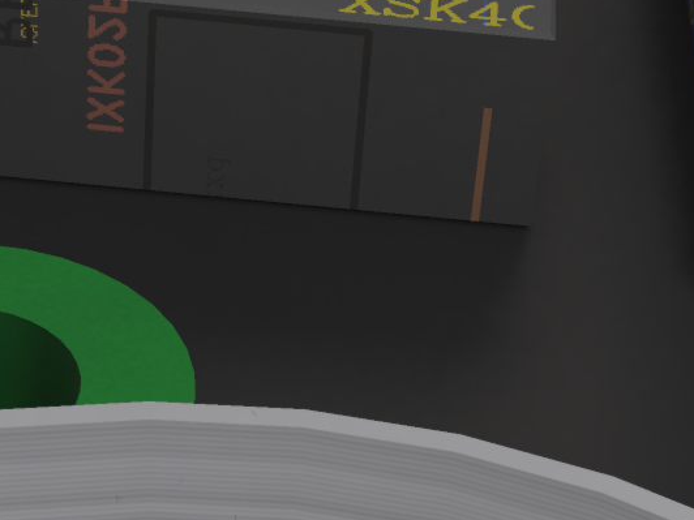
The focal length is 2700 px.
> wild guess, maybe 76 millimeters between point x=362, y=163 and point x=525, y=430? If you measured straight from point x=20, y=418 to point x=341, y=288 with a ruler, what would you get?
I'd say 123 millimeters.
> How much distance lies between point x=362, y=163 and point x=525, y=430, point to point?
About 56 millimeters, straight-line.
